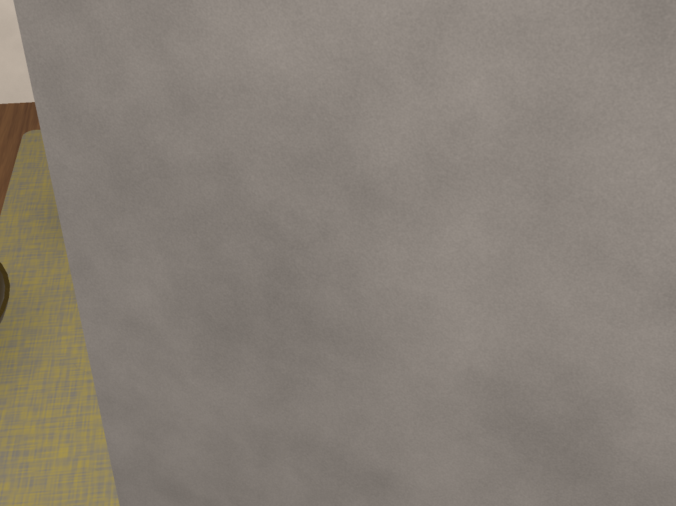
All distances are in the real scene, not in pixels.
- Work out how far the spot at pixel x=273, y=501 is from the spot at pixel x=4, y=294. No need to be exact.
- 28 cm
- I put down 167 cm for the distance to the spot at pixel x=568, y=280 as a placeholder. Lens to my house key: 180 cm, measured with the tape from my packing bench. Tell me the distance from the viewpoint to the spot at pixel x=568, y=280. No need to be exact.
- 24 cm
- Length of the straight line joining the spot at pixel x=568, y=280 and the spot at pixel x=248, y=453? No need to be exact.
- 16 cm
